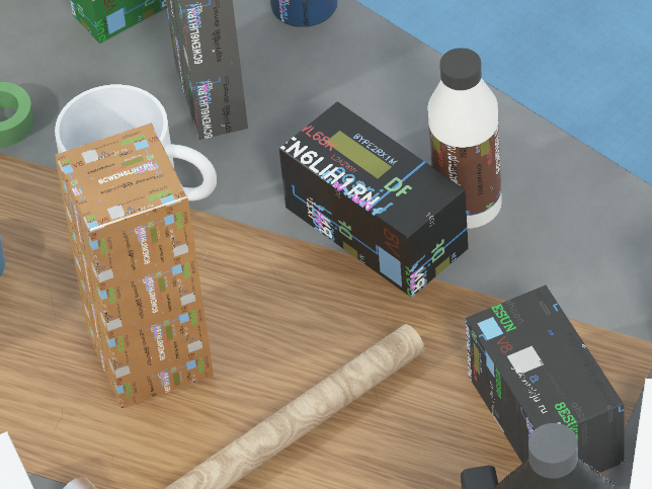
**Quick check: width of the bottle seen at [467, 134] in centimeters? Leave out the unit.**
5

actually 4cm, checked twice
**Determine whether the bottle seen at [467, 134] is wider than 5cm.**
no

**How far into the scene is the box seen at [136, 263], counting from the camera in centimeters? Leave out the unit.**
200

